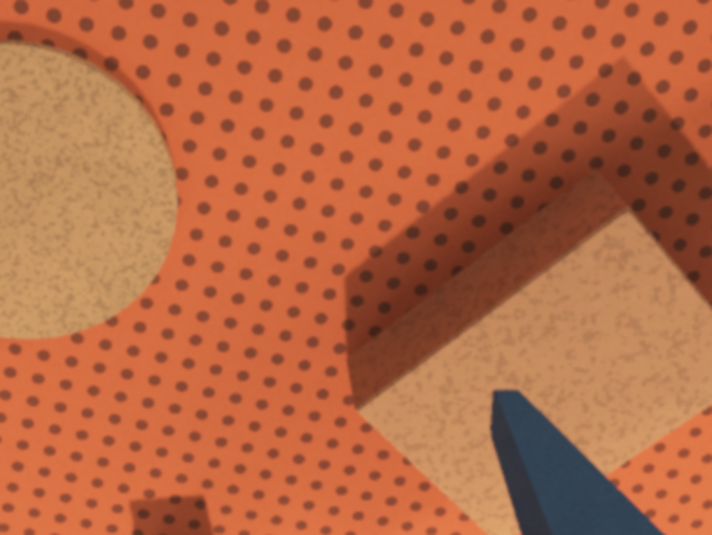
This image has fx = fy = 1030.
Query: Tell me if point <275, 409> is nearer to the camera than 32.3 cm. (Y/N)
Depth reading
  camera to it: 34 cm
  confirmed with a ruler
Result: N
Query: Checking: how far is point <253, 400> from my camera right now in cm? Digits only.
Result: 33.8
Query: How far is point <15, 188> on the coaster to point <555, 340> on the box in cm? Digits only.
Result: 16.2
